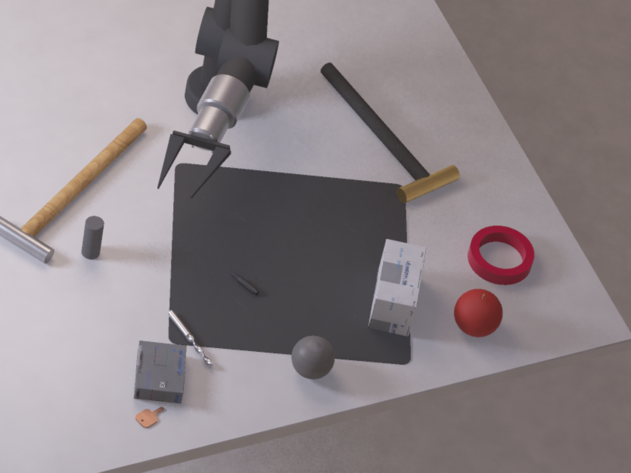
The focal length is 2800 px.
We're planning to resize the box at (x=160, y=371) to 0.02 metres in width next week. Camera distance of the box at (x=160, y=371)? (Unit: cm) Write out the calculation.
Actual span ~ 7.3 cm
Opposite edges: (136, 369), (184, 374)
Span in the image = sqrt((184 - 136)**2 + (374 - 369)**2) = 48 px
Distance = focal length * actual span / span in the image = 2800 * 7.3 / 48 = 425.8 cm
